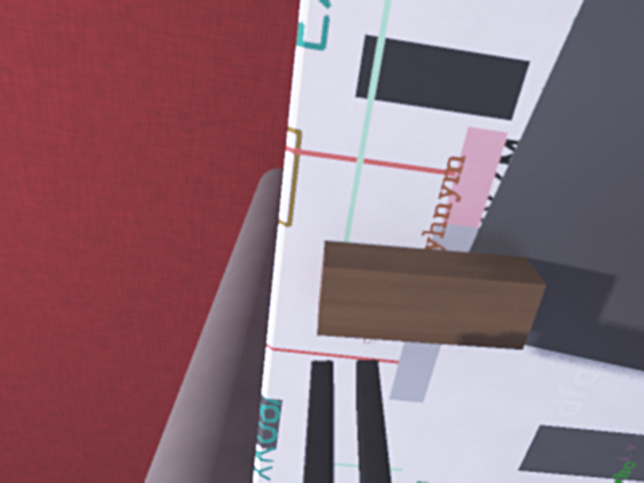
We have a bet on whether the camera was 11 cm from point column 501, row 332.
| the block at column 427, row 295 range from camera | 13.6 cm |
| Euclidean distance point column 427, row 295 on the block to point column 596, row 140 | 6.4 cm |
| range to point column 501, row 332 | 14.2 cm |
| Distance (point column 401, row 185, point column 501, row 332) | 5.3 cm |
